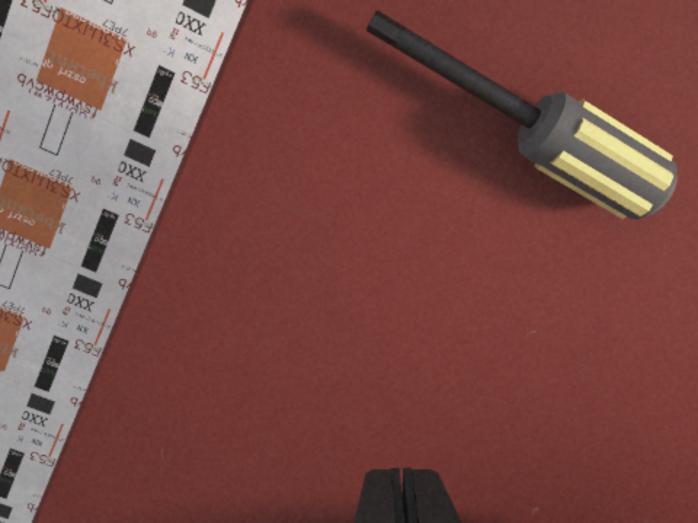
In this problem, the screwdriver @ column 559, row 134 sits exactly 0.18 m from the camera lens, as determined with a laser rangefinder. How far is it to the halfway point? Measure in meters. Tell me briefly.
Going by the figure you gave, it's 0.09 m.
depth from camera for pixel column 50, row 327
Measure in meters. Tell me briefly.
Depth: 1.1 m.
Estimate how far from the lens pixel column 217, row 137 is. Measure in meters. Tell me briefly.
Depth: 0.2 m.
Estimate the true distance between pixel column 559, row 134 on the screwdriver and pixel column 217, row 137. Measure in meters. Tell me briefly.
Straight line: 0.1 m.
